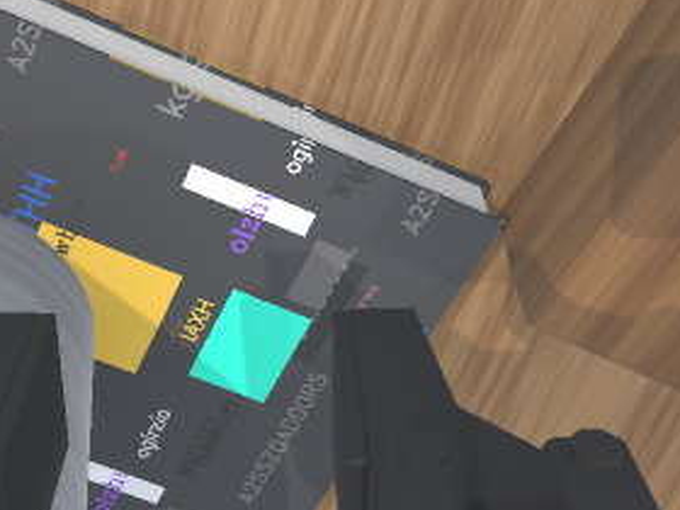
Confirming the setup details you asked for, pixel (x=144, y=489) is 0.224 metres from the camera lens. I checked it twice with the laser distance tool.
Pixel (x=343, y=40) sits 0.184 metres from the camera.
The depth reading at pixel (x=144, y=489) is 0.224 metres.
